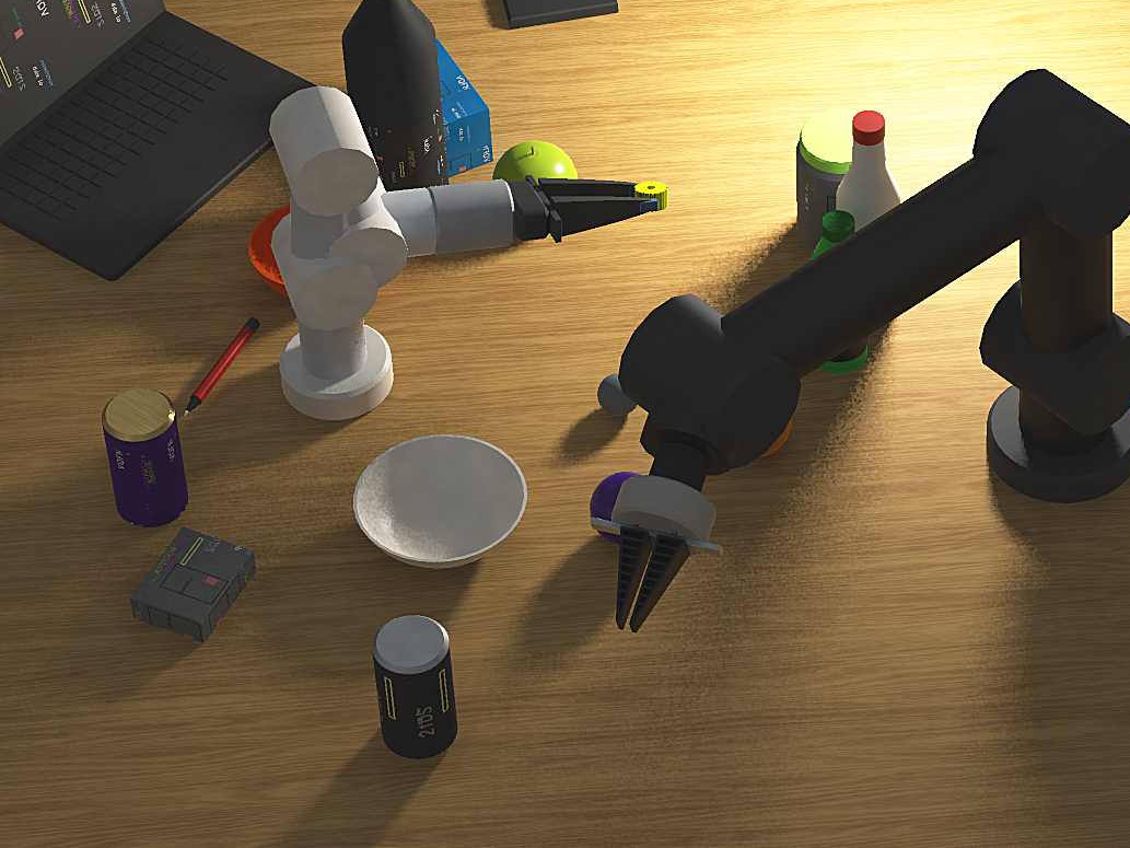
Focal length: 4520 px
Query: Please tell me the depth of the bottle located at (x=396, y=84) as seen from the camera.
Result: 4.22 metres.
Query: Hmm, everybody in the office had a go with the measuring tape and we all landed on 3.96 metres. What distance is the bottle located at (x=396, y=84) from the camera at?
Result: 3.96 metres from the camera.
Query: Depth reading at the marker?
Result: Depth: 3.99 metres.
